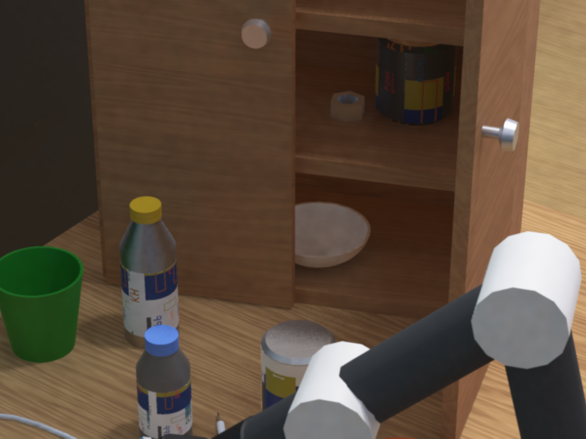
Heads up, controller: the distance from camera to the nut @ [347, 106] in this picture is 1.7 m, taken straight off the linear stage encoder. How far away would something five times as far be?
8.5 m
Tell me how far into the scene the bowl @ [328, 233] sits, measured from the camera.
about 1.81 m
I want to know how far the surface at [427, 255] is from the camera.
about 1.78 m
